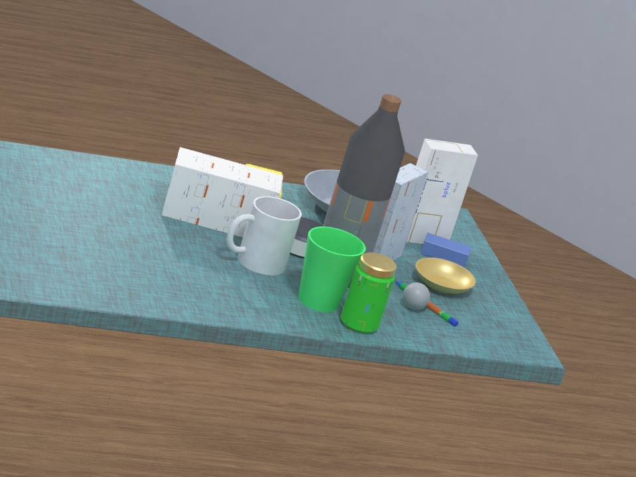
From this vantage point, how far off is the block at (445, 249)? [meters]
3.88 m.

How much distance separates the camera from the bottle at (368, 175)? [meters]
3.61 m.

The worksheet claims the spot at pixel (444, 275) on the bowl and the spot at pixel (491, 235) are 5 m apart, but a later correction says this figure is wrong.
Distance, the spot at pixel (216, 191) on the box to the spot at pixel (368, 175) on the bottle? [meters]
0.27 m.

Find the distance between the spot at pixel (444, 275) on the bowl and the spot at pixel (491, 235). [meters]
2.3 m.

